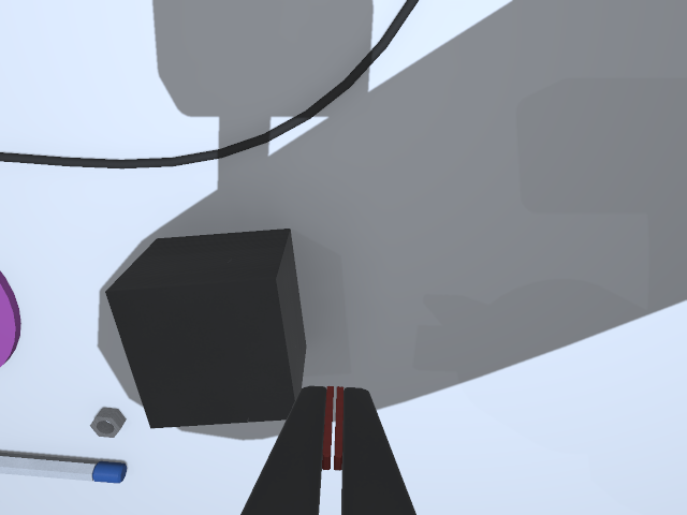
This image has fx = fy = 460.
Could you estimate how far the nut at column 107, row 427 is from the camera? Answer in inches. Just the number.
9.1
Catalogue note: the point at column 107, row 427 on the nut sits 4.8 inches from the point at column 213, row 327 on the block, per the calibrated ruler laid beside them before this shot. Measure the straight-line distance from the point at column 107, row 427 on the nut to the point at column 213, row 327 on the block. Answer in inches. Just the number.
4.8
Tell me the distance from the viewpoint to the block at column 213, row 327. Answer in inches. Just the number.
6.2
